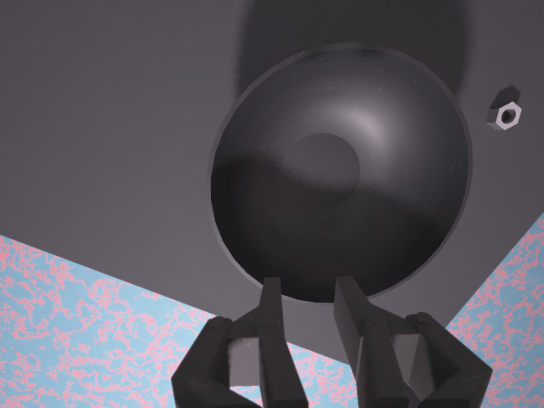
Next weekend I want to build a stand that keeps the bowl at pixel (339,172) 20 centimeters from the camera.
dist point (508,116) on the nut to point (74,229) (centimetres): 38
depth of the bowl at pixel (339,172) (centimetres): 23
